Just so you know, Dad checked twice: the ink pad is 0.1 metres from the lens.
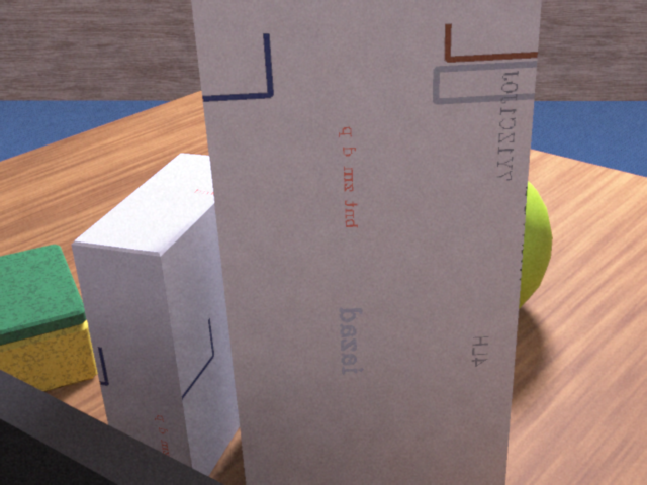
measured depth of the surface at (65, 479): 0.18 metres
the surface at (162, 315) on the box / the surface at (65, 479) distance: 0.06 metres
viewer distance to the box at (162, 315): 0.24 metres
